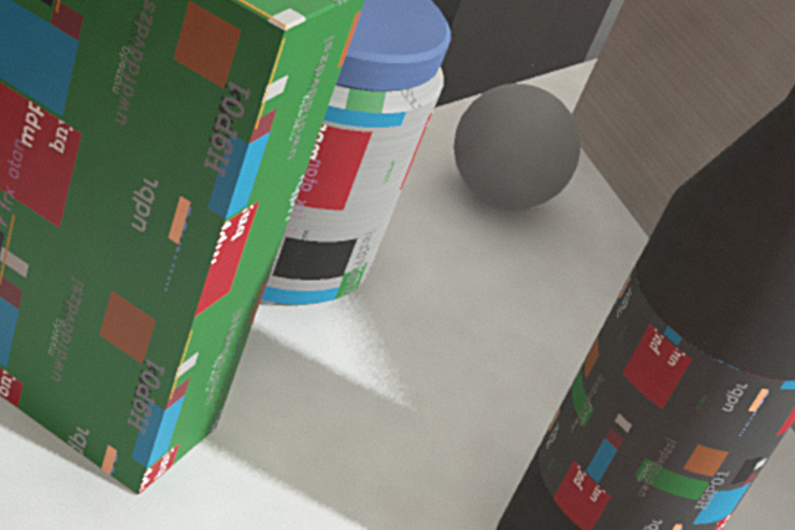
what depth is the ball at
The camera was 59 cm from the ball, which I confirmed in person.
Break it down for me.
Distance from the camera = 59.0 cm (your figure)
Answer: 59.0 cm
